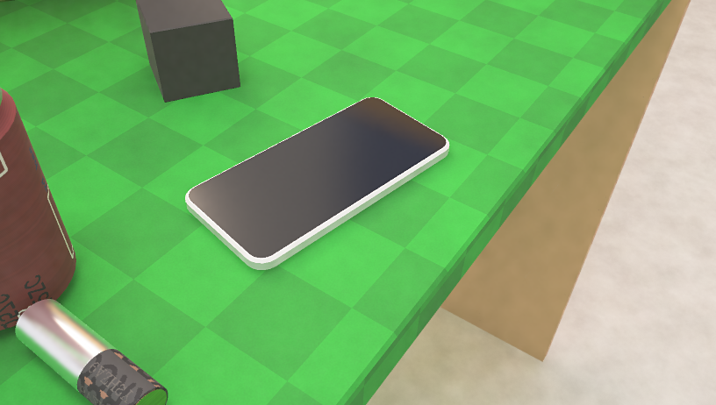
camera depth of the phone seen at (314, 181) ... 35 centimeters
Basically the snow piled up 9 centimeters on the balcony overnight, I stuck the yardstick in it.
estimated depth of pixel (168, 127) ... 39 centimeters
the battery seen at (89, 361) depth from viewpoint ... 25 centimeters
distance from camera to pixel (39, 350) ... 26 centimeters
